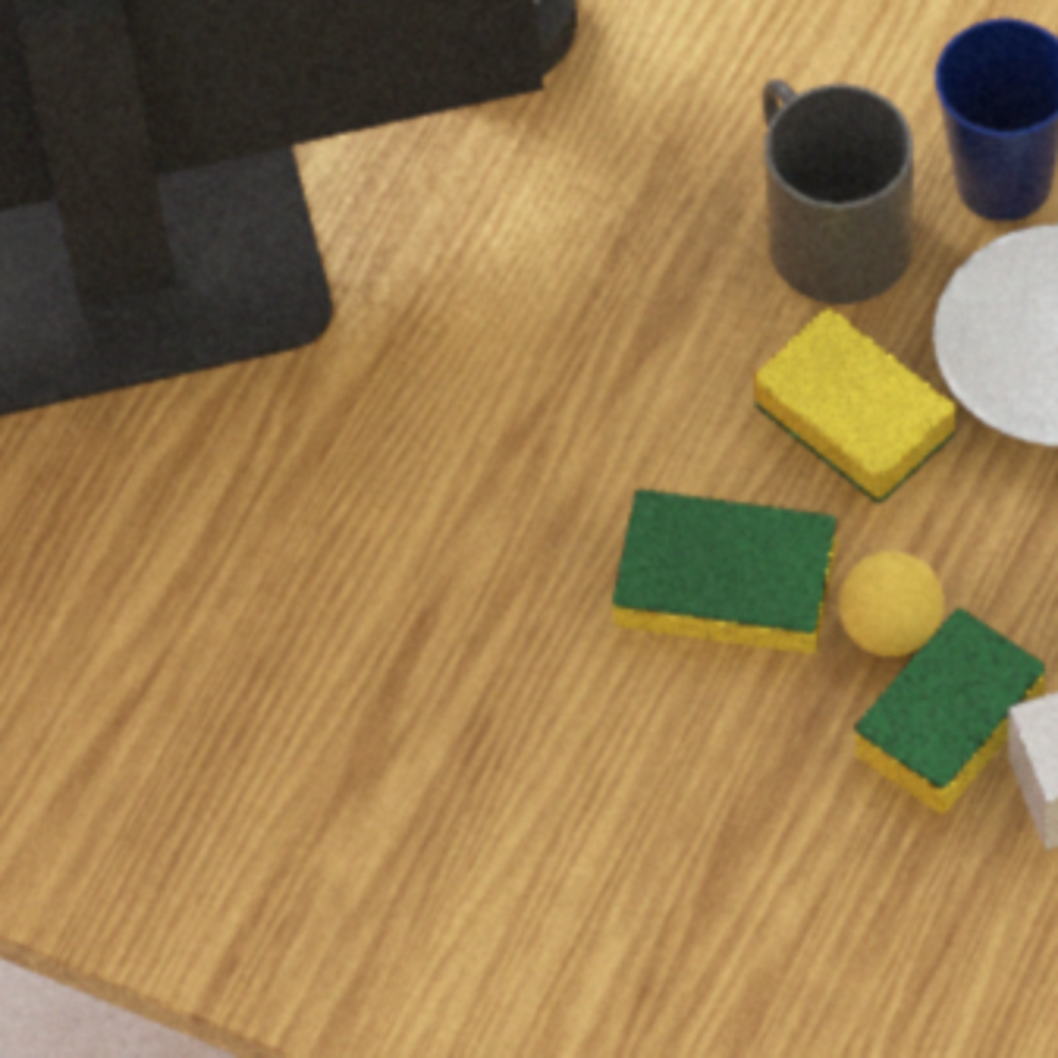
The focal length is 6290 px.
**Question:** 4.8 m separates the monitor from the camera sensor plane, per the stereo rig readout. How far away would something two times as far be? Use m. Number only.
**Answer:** 9.6

